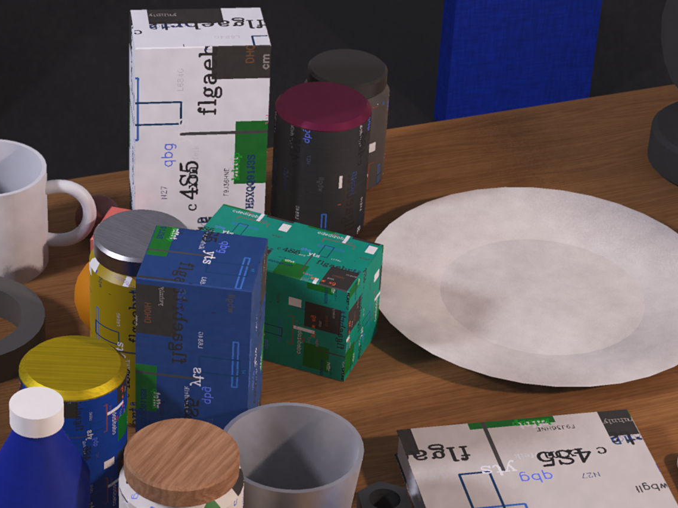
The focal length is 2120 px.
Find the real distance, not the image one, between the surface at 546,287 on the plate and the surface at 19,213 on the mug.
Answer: 0.4 meters
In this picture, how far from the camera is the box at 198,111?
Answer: 1.56 meters
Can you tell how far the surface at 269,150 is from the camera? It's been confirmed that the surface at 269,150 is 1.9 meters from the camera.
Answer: 1.9 meters
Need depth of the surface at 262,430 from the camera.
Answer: 1.41 meters
